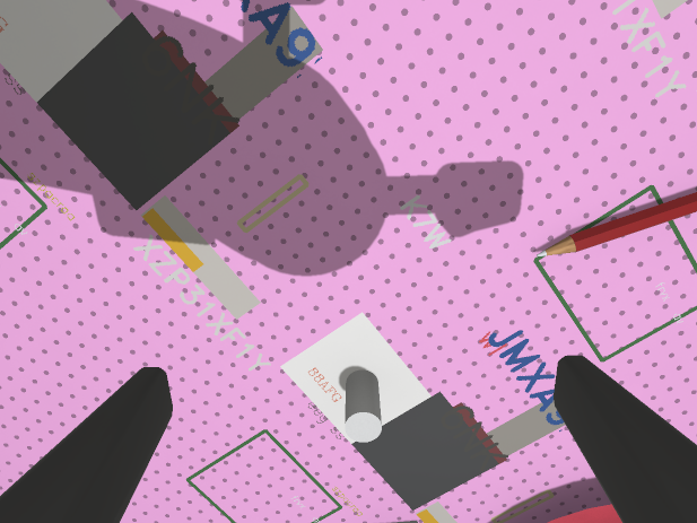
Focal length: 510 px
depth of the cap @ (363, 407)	21 centimeters
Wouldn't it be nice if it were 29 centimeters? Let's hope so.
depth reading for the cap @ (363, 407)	21 centimeters
